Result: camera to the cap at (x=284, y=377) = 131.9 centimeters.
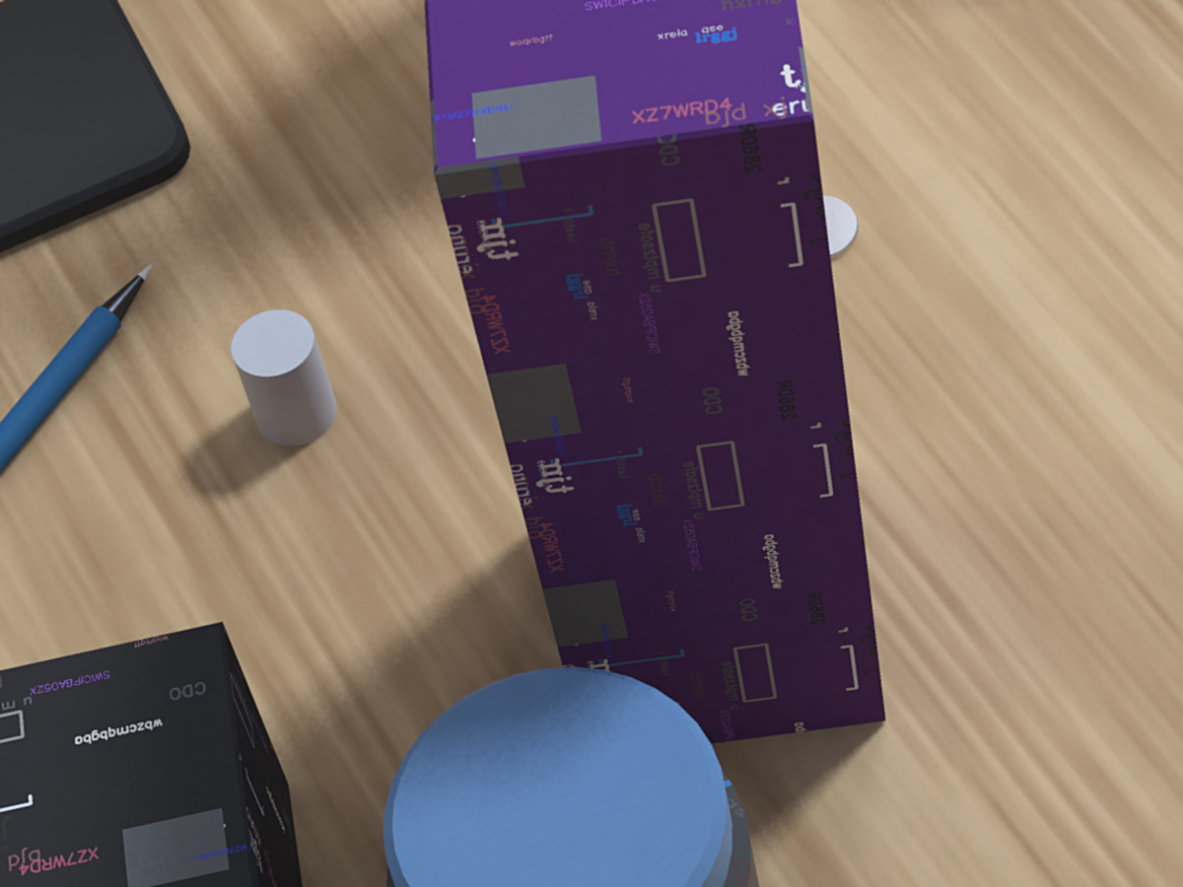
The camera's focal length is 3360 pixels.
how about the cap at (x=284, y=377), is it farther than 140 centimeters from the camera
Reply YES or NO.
NO

